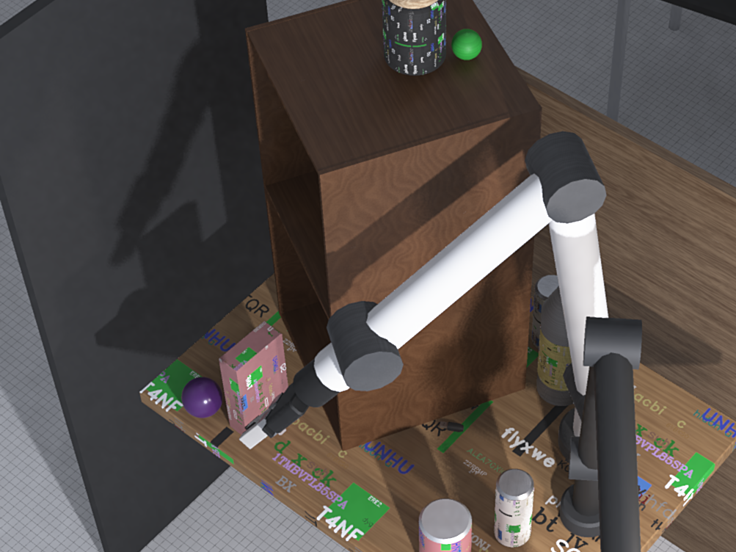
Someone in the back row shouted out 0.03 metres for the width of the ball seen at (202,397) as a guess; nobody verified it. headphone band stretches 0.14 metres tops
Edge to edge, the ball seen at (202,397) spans 0.06 metres.
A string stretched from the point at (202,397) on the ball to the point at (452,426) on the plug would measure 0.38 metres.
